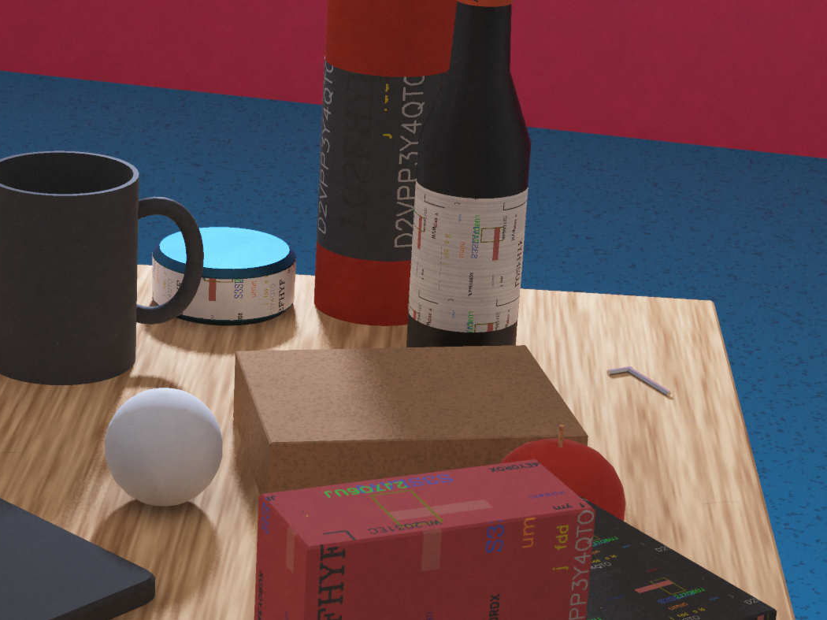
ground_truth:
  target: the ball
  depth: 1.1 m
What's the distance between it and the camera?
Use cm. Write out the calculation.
Distance from the camera ≈ 110.0 cm (as stated)
No estimate is needed, so the answer is 110.0 cm.
